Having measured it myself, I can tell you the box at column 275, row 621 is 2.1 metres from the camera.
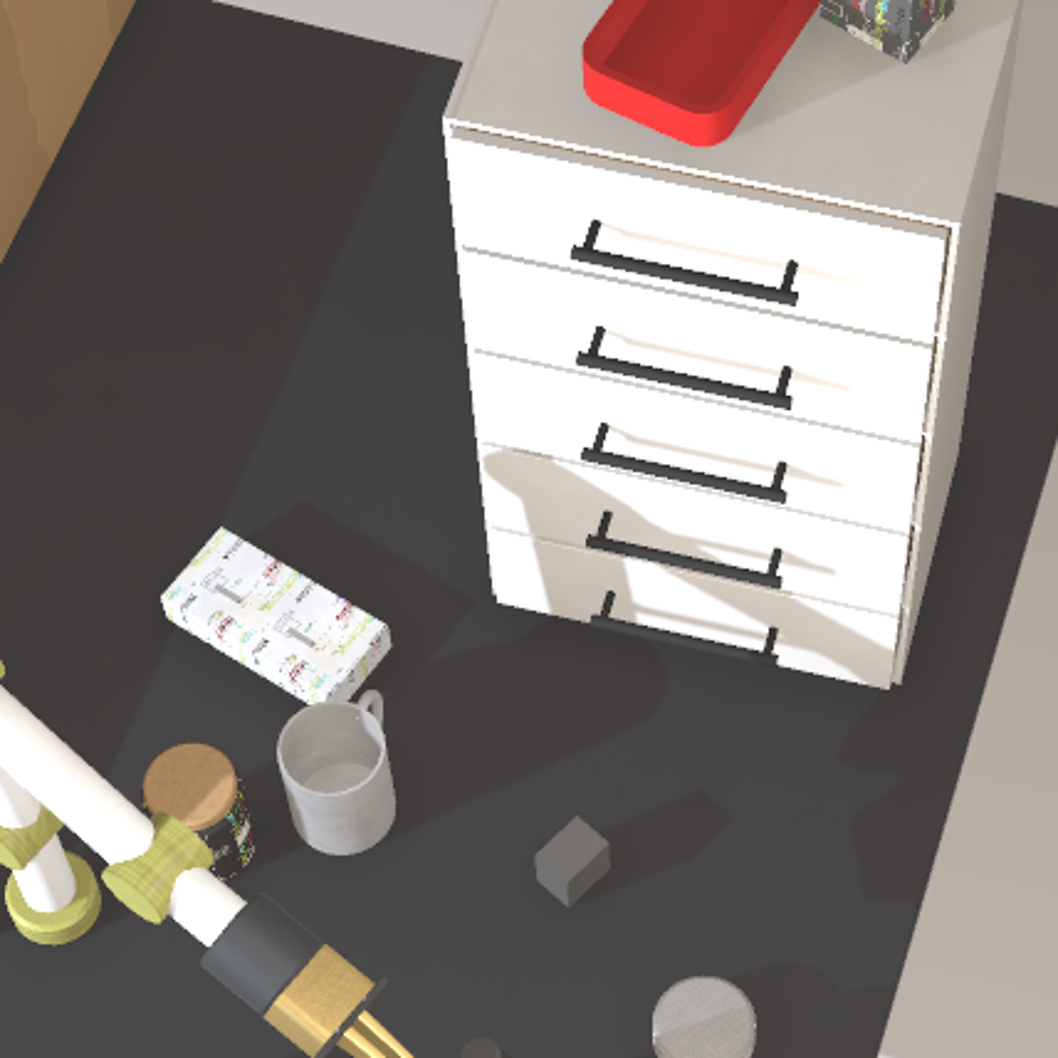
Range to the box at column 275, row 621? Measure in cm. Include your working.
Distance = 210.0 cm (your figure)
No estimate is needed, so the answer is 210.0 cm.
